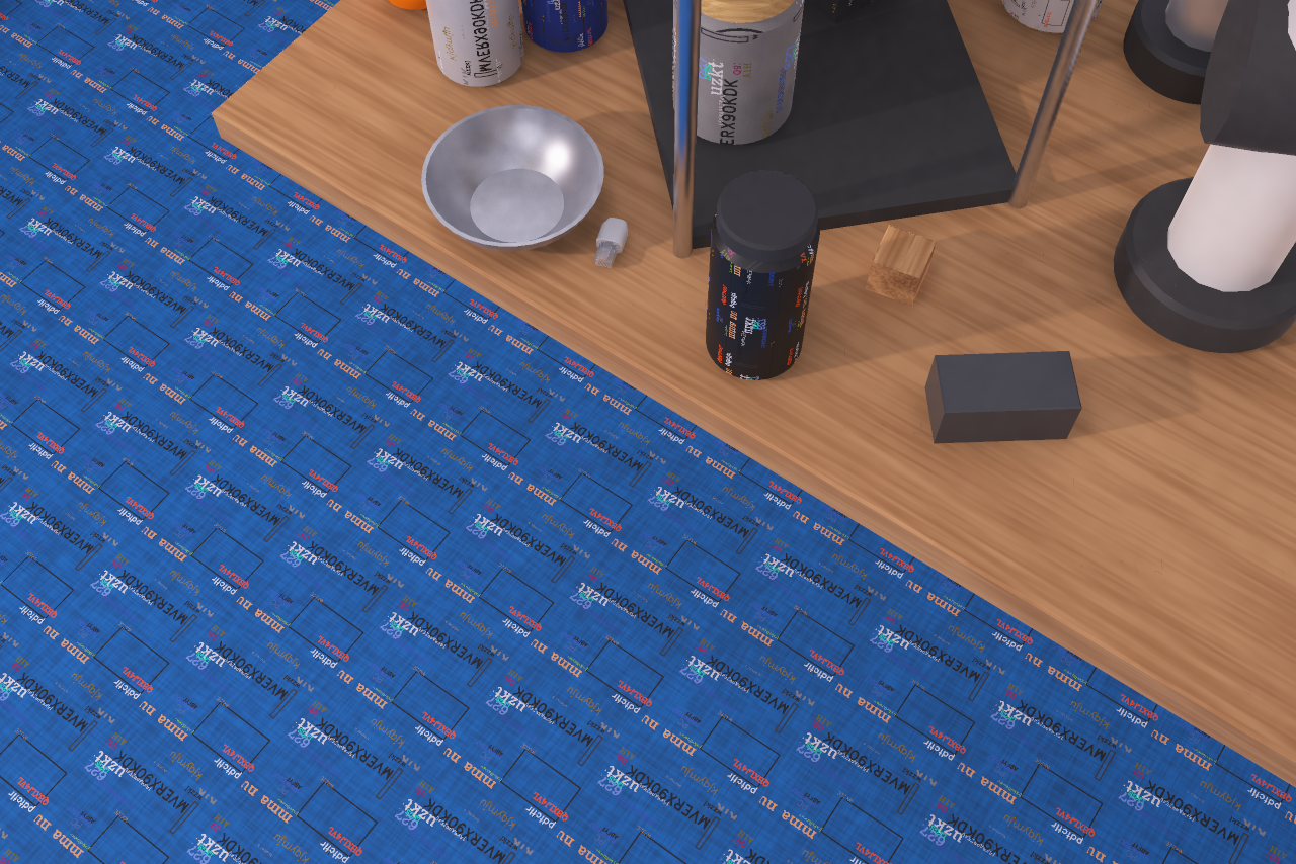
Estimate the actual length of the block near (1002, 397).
It comes to about 89 millimeters.

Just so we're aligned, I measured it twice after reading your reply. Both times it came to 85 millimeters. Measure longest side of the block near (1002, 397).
According to the information above, 85 millimeters.

